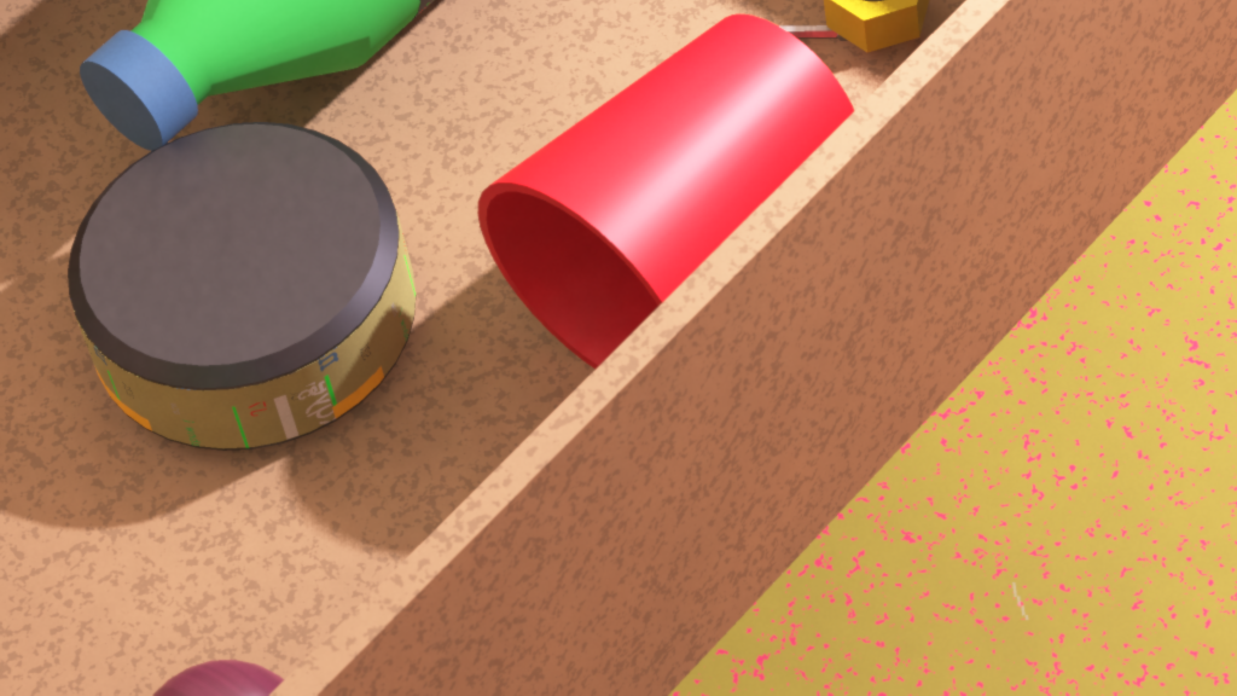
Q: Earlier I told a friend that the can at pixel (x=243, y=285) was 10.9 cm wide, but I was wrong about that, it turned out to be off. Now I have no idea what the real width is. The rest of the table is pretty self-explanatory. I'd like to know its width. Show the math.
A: Depth ≈ 96.0 cm
Edge pixels: (85, 338), (401, 233)
Size in the image = √((401 − 85)² + (338 − 233)²) = 333 px
Focal length ≈ 3820 px
Physical size = depth × size in the image / focal length = 96.0 × 333 / 3820 = 8.4 cm
